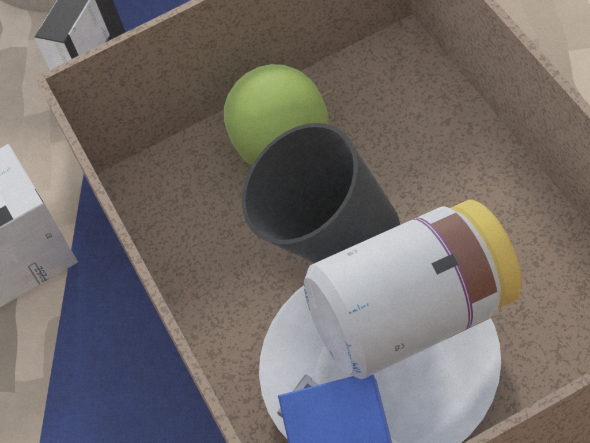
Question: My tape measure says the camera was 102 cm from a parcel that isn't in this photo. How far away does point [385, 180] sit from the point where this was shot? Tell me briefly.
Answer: The camera is 94 cm from point [385, 180].

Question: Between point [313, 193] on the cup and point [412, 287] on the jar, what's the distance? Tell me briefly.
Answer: Roughly 16 cm.

